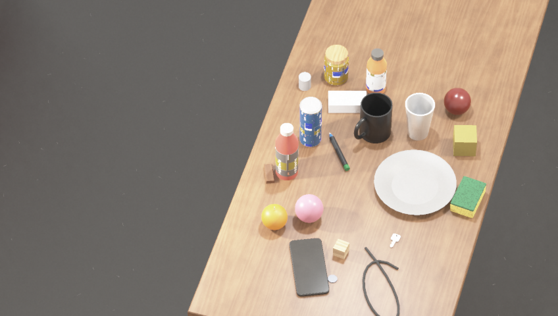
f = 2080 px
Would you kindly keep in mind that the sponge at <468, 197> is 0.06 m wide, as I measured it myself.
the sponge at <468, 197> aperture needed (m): 0.06
